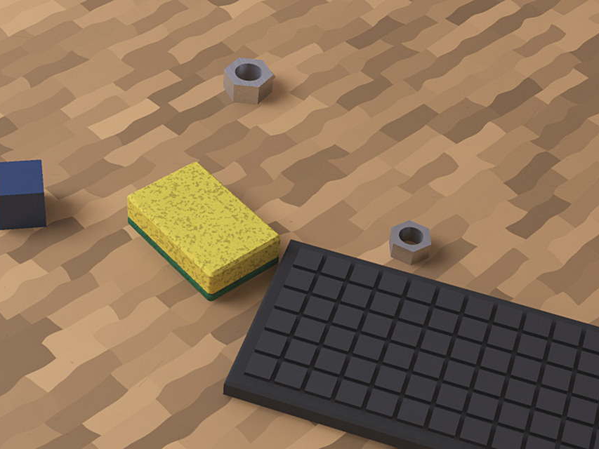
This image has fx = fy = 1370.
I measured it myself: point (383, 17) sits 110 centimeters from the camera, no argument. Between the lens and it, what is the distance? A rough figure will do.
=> 110 centimeters
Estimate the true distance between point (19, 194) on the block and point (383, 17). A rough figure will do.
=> Around 36 centimeters
